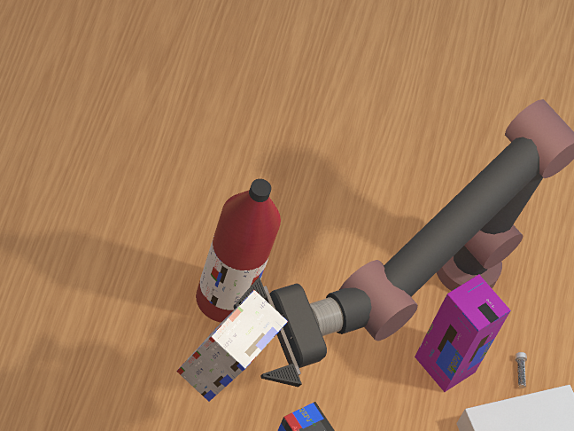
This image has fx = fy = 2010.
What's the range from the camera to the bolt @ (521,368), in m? About 3.14 m.
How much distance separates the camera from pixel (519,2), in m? Around 3.58 m.
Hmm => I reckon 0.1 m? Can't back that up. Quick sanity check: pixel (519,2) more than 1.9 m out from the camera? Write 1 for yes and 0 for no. 1
